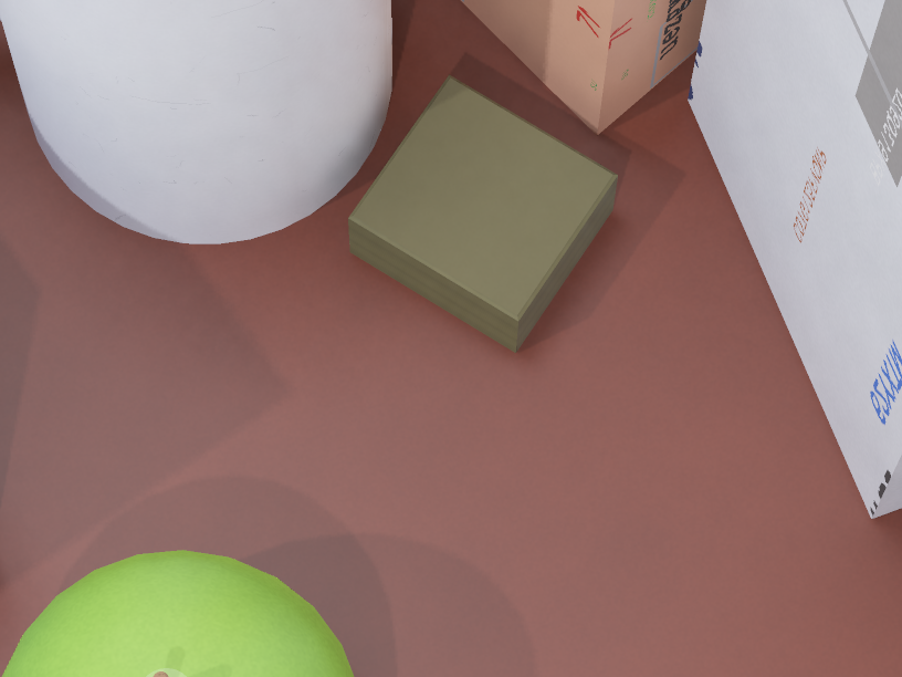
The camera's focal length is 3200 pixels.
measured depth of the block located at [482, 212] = 21.9in.
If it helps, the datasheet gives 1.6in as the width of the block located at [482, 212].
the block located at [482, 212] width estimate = 1.6in.
